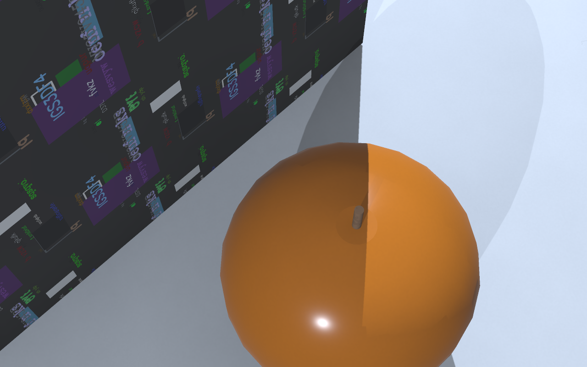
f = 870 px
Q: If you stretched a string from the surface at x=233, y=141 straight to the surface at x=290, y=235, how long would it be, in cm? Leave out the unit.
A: 8.7
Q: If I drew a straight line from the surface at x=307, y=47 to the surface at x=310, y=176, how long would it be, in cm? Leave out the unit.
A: 7.8
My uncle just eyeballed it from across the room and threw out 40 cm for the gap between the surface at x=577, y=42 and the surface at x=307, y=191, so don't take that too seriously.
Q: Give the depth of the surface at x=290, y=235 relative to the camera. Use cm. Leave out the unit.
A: 23.3
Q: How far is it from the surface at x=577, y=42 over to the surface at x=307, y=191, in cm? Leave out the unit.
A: 16
